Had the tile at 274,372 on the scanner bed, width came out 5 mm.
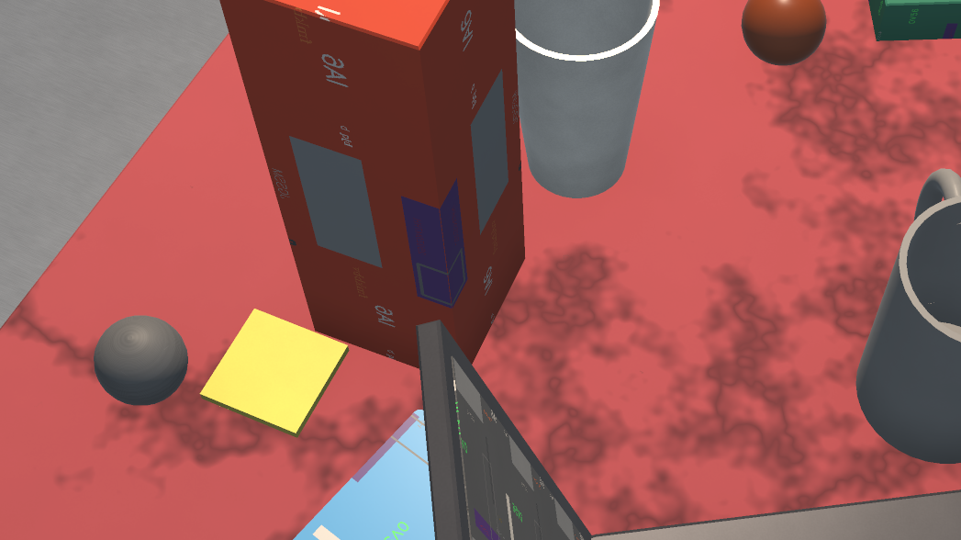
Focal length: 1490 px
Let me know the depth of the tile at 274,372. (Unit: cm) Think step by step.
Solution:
5 mm can't be right, so I'll go by the picture.
True size ≈ 4.9 cm
Edge pixels: (227, 352), (323, 391)
Size in the image = √((323 - 227)² + (391 - 352)²) = 104 px
Distance = focal length · true size / size in the image = 1490 · 4.9 / 104 = 70.2 cm
